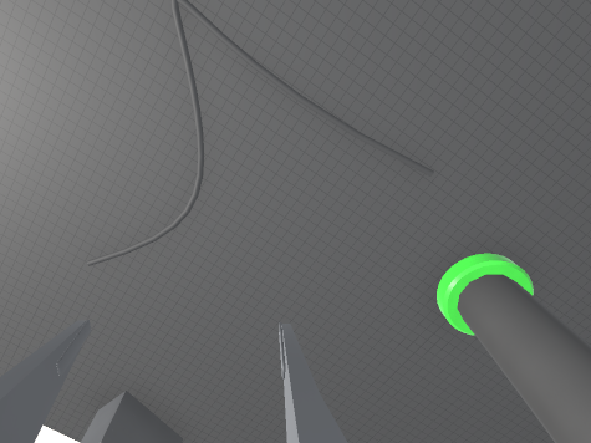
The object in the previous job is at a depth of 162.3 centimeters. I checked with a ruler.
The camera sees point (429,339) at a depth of 44.8 centimeters.
